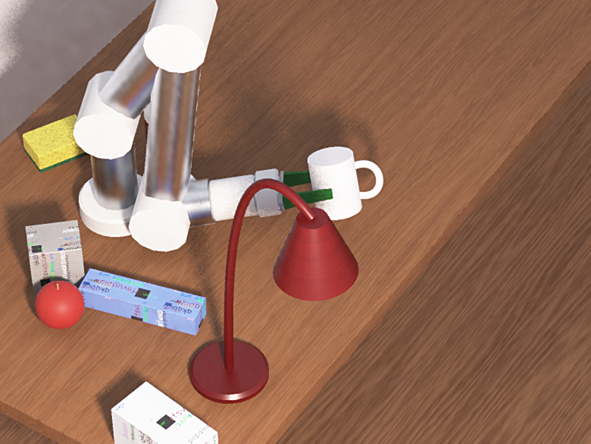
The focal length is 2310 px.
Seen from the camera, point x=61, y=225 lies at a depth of 3.3 m.
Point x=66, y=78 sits 4.11 m from the camera.
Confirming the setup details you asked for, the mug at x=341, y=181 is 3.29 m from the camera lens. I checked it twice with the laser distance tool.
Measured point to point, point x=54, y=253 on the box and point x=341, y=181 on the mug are 0.42 m apart.
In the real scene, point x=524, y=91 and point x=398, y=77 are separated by 0.2 m, point to point.
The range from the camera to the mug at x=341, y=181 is 3.29 m.
